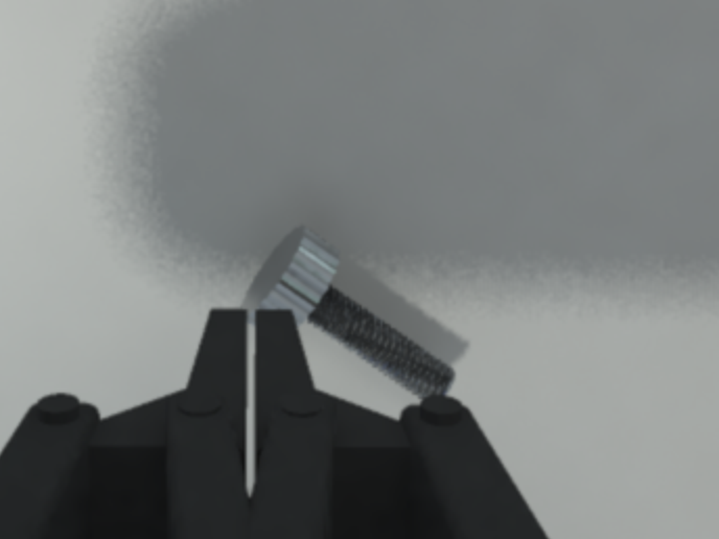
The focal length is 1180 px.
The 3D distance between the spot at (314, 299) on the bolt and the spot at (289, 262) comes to 0.7 cm.
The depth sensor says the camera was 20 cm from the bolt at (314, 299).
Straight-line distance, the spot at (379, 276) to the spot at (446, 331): 1.7 cm.
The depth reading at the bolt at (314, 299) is 20 cm.
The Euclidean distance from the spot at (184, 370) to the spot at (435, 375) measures 4.8 cm.
